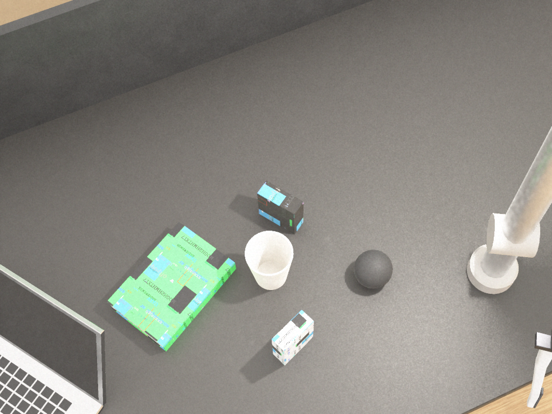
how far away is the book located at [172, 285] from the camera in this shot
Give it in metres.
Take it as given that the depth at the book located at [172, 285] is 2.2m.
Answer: 2.2m
